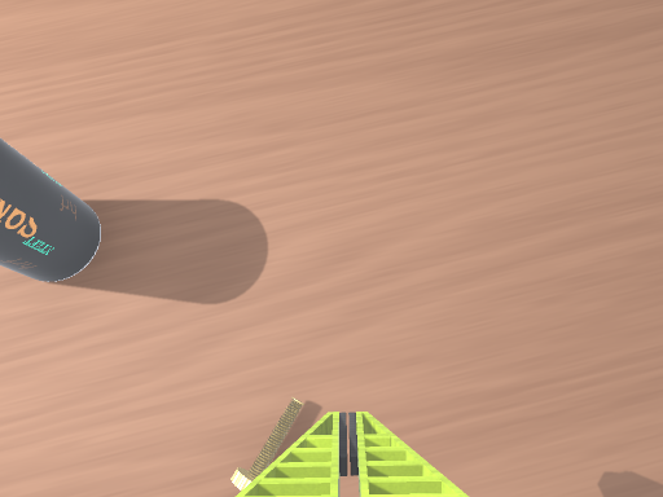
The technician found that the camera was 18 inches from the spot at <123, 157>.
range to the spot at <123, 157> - 18 inches
